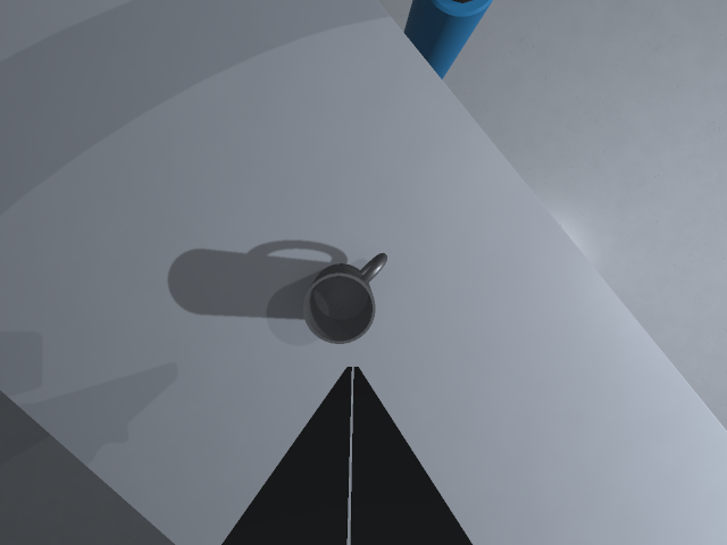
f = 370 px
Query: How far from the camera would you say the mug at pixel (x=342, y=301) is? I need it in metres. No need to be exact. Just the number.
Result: 0.47
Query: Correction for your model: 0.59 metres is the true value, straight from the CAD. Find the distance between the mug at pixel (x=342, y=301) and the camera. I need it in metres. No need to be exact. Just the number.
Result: 0.59
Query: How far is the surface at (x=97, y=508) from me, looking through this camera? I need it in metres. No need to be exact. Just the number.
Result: 1.53
